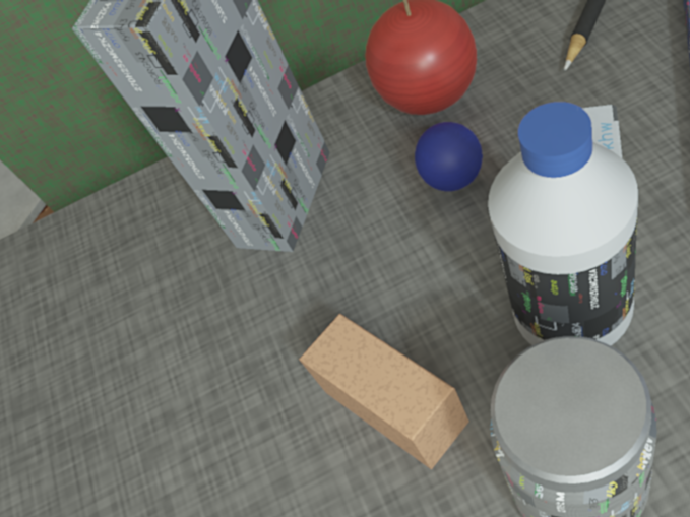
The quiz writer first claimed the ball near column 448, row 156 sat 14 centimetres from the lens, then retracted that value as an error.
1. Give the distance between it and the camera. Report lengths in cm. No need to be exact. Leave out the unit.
44
